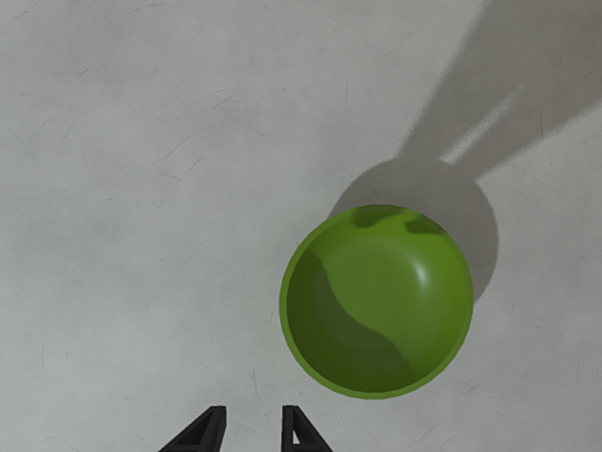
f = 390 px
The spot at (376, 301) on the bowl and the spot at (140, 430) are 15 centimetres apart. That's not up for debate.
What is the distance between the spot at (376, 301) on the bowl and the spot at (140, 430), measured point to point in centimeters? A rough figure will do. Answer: 15 centimetres
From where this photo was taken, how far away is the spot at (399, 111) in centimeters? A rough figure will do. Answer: 22 centimetres
